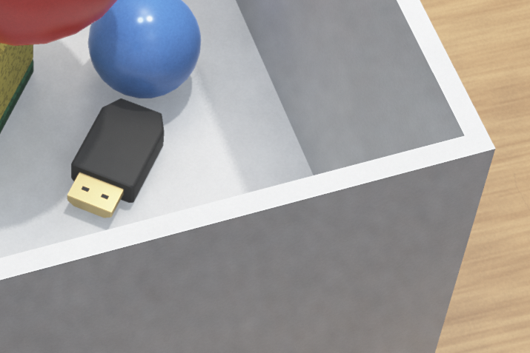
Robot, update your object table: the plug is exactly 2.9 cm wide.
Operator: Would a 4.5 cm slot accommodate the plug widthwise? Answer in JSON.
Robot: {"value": true}
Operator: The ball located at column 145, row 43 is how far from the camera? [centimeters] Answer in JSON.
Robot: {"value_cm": 81.8}
